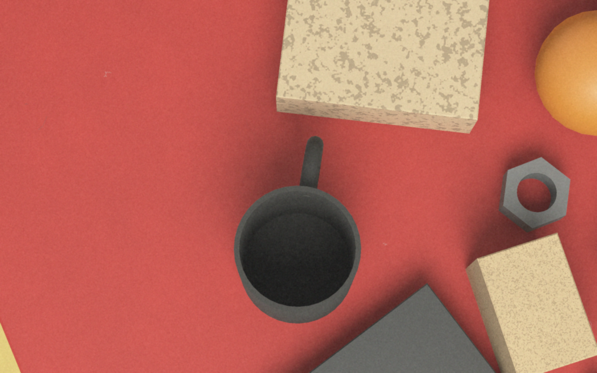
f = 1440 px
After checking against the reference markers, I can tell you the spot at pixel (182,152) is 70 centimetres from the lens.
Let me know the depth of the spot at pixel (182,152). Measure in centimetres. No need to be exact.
70 centimetres
